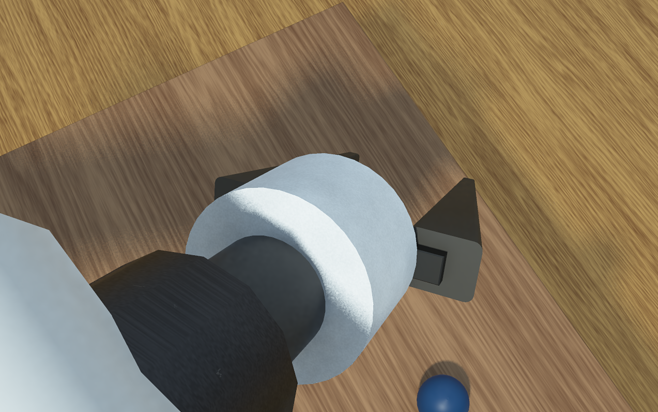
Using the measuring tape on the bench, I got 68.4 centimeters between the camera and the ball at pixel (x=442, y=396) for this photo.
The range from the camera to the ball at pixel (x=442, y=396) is 68.4 centimeters.
